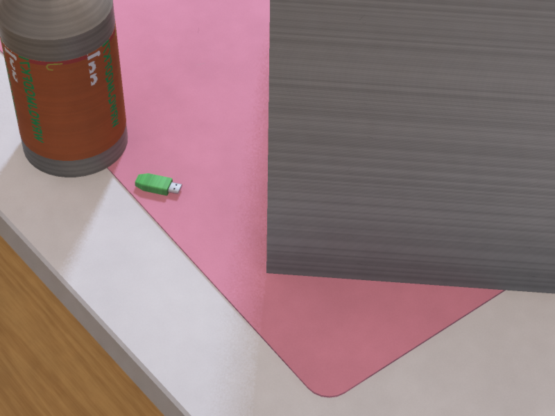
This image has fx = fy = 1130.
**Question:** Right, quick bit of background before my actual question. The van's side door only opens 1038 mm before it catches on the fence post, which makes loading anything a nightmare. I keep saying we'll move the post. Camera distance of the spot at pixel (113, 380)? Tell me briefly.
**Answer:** 1697 mm.

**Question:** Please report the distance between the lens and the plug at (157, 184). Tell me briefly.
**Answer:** 712 mm.

